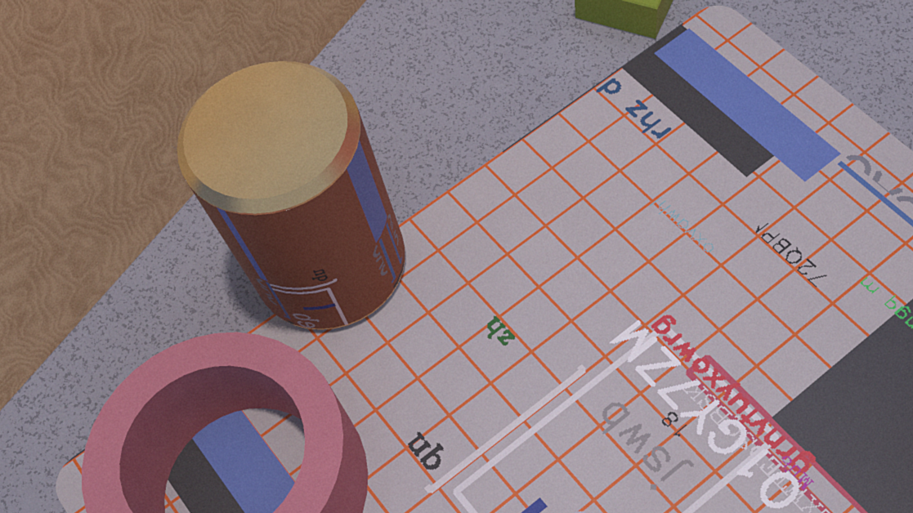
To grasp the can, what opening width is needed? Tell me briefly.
Around 71 millimeters, I'd say.
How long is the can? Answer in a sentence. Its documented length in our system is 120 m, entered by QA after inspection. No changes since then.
It looks closer to 124 millimeters, so I'd double-check that 120 m.
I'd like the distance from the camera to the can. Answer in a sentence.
I'd estimate 407 millimeters.
